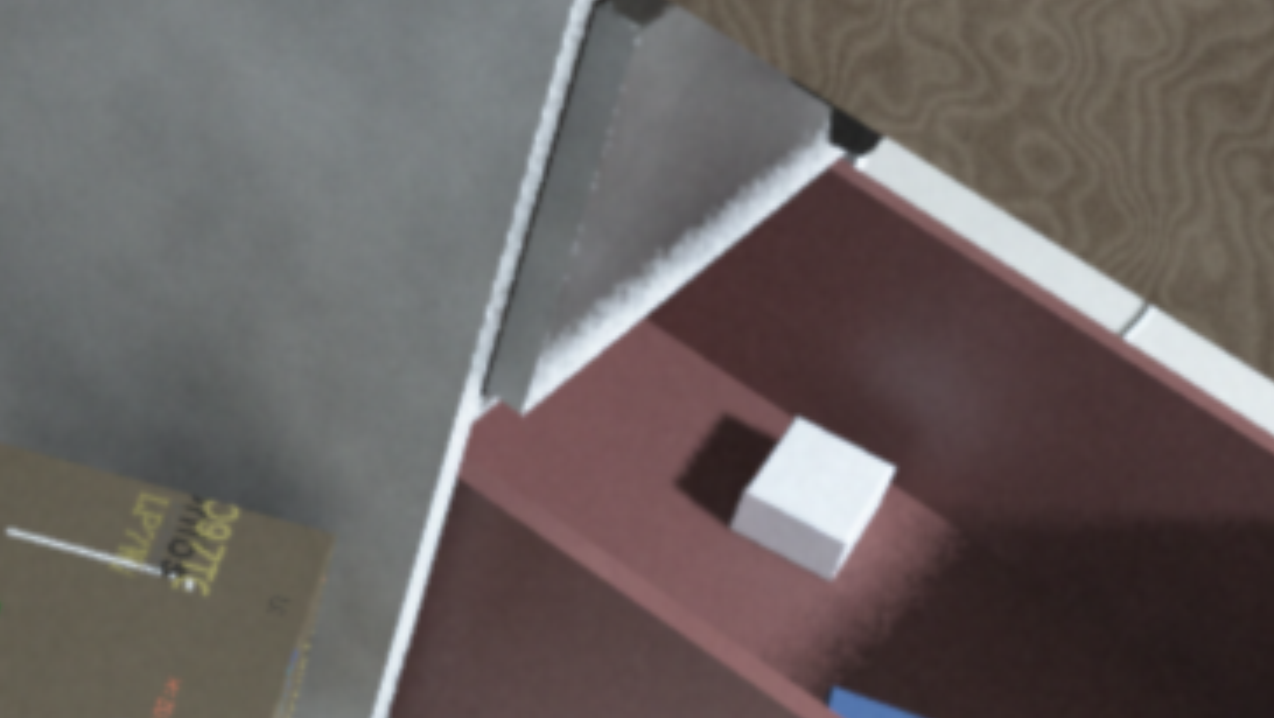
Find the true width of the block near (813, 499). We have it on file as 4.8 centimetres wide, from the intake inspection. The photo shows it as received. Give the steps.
Physical size = 4.8 cm (as stated)
Answer: 4.8 cm
